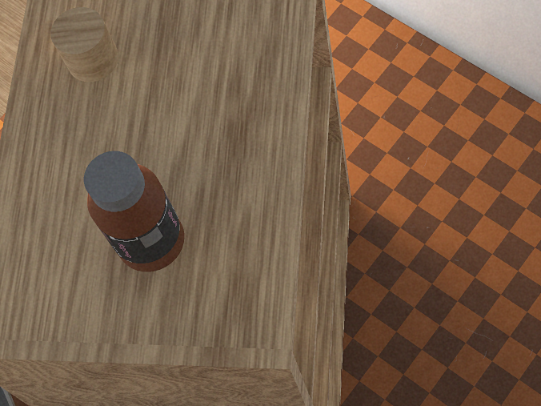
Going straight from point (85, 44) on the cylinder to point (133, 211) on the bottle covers 6 inches.
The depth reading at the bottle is 23 inches.
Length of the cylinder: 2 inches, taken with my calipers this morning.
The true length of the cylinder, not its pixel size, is 2 inches.
